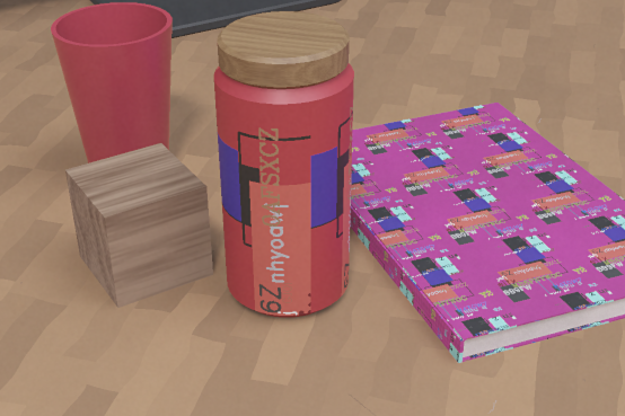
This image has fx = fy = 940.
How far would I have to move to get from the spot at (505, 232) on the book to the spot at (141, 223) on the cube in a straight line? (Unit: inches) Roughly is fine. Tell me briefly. About 8 in.
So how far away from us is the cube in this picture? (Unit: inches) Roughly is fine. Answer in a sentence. I'd estimate 19 in.
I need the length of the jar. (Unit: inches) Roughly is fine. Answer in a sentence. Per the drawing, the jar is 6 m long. About 6 in, going by the photo. Is 6 m a typo?
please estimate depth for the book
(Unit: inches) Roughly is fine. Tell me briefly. 21 in, roughly.
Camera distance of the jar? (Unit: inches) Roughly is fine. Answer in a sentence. Its depth is about 17 in.
